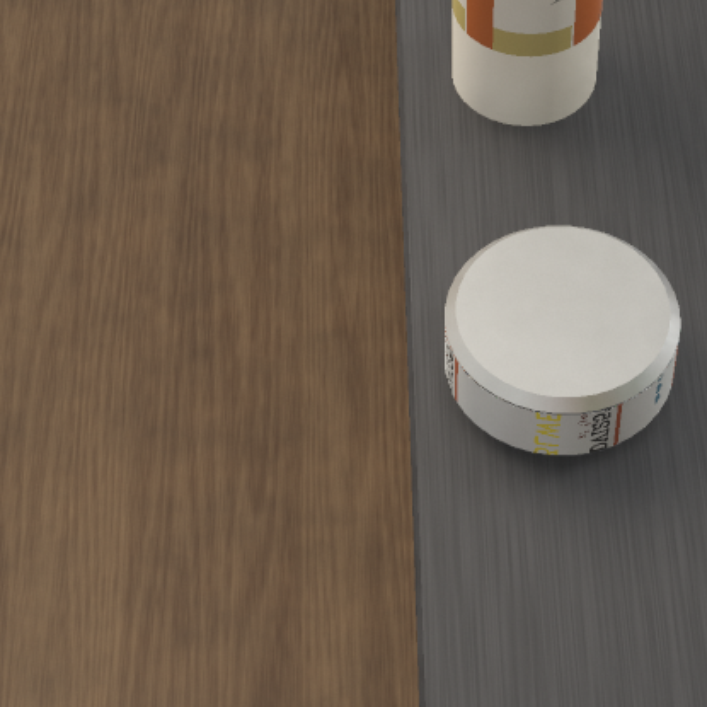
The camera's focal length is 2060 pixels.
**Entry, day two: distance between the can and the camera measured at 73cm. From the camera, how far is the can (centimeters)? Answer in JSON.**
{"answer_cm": 73}

